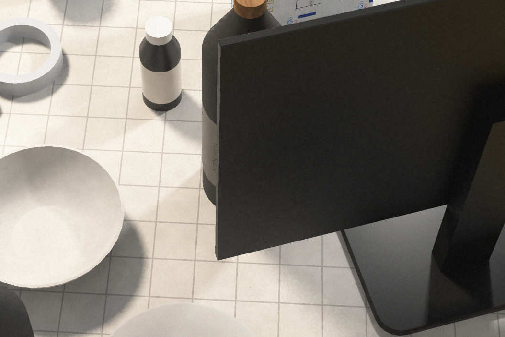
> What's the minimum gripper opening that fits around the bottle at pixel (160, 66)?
About 0.05 meters
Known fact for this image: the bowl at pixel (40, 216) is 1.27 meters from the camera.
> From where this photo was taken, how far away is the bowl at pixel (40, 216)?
1.27 meters
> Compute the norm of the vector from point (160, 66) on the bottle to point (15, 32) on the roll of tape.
About 0.22 meters
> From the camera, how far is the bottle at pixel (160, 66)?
About 1.28 meters
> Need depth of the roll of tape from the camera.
About 1.41 meters
